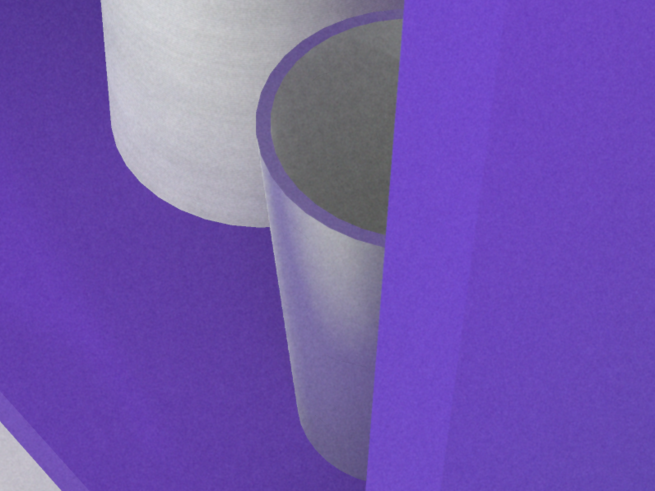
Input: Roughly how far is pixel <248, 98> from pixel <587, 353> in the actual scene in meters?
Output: 0.179 meters
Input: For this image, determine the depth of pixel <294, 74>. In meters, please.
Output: 0.405 meters
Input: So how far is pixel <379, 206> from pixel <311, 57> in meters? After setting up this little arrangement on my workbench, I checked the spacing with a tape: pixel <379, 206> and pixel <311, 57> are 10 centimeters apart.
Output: 0.1 meters
